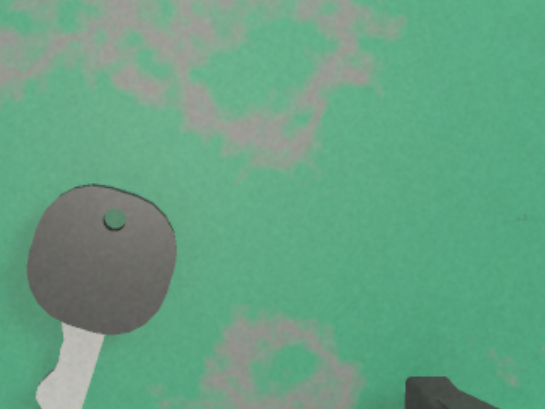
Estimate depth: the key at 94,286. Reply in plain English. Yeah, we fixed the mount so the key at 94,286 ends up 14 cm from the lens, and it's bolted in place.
The depth is 14 cm.
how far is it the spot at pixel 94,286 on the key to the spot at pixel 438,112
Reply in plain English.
Straight line: 6.9 cm.
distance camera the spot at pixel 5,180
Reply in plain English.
The depth is 13.9 cm.
